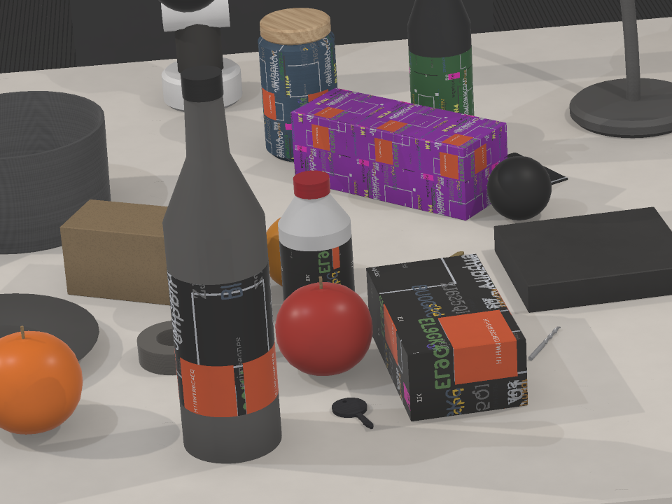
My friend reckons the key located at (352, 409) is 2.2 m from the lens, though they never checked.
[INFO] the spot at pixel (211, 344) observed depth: 1.8 m
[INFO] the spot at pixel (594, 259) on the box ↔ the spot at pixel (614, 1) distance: 3.6 m
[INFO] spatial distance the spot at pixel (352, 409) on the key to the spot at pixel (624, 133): 0.6 m
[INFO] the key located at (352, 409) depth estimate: 1.9 m
